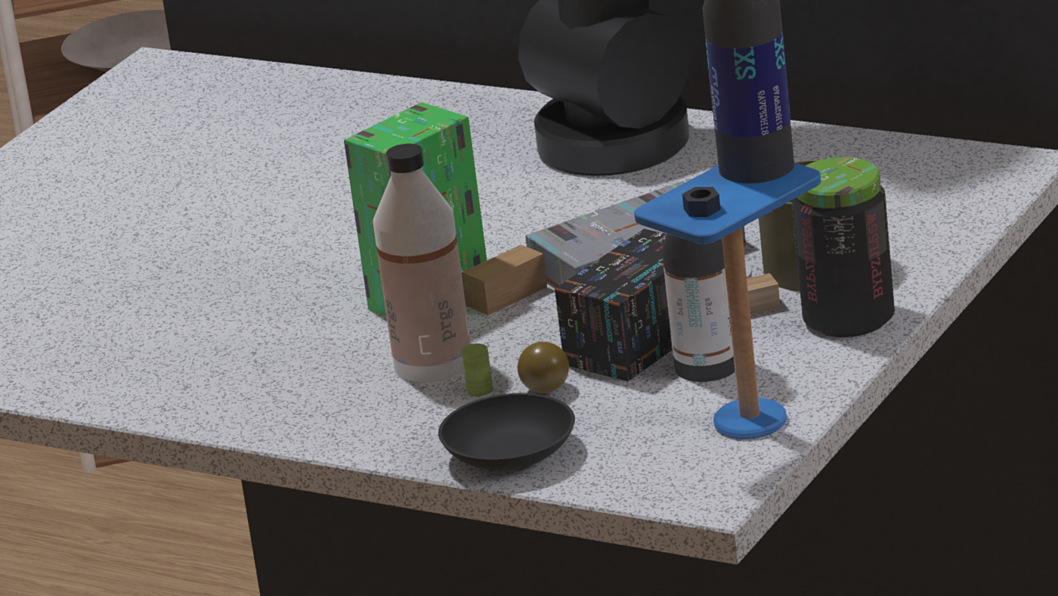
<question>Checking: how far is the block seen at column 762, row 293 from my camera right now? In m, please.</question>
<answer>3.4</answer>
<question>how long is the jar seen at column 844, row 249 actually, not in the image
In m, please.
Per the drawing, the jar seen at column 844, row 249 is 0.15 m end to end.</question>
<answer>0.15</answer>
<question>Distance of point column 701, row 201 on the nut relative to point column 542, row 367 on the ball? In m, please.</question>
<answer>0.26</answer>
